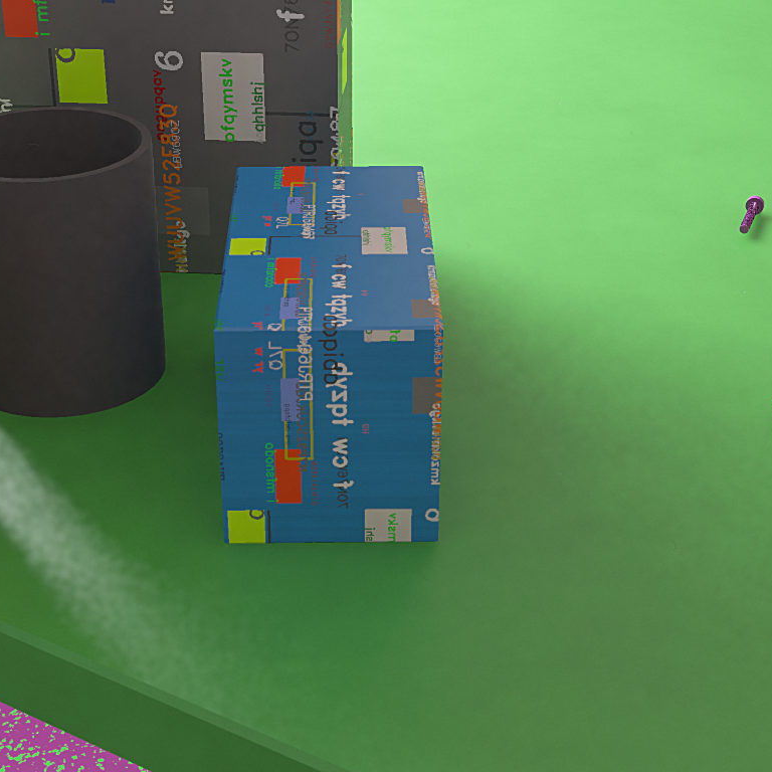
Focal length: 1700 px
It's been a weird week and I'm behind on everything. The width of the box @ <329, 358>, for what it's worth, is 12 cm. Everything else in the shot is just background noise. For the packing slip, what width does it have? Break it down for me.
Actual span = 12.0 cm (as stated)
So the width is 12.0 cm.
